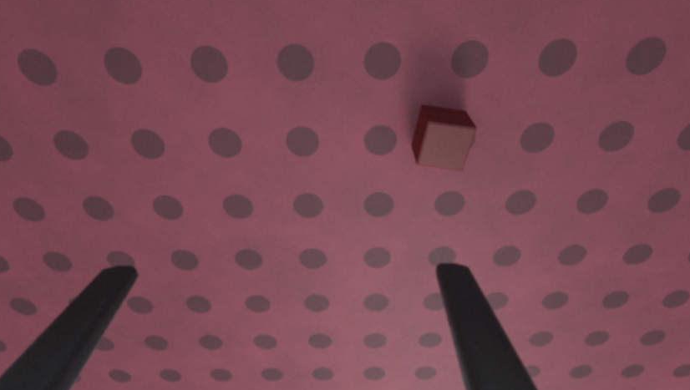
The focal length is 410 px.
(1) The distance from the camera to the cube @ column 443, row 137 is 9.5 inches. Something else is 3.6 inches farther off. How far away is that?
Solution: 13.1 inches
